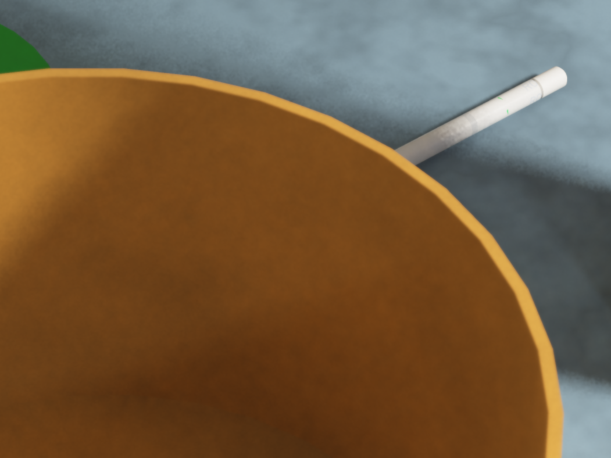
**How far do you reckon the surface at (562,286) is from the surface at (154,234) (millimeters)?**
141

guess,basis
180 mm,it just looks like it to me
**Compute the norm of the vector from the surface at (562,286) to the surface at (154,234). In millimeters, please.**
141

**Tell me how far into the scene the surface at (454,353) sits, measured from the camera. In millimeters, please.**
459

